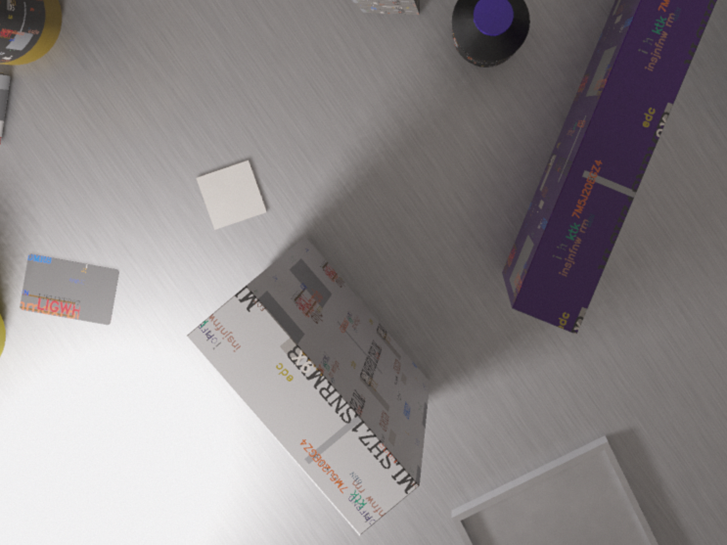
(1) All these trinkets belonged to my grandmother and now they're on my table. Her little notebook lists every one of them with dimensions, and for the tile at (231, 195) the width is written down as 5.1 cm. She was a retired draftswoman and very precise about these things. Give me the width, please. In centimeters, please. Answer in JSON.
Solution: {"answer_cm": 5.1}
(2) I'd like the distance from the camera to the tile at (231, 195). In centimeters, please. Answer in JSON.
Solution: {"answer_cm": 98.6}
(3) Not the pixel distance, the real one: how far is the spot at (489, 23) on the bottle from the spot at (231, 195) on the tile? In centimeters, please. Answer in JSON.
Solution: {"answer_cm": 33.4}
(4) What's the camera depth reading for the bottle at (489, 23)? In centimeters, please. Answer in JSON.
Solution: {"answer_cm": 79.7}
